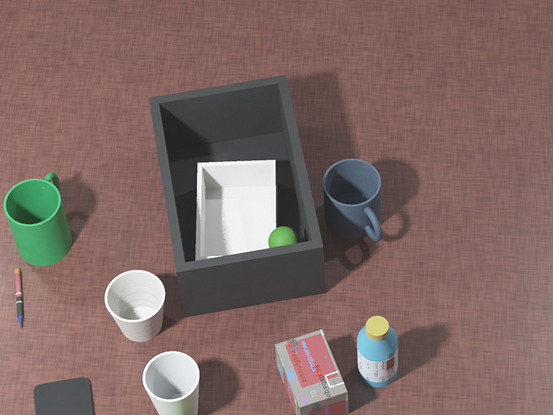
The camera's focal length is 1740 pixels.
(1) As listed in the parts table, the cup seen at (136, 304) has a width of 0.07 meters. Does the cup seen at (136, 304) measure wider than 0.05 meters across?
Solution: Yes.
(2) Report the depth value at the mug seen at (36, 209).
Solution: 2.14 meters.
